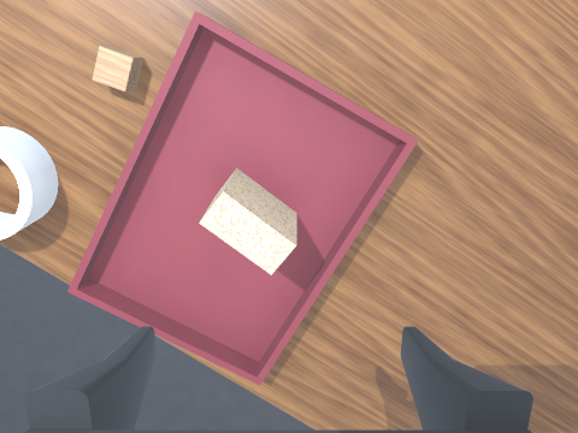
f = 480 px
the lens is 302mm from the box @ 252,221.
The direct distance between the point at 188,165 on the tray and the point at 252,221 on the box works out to 93mm.
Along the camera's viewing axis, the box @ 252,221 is 302mm out.
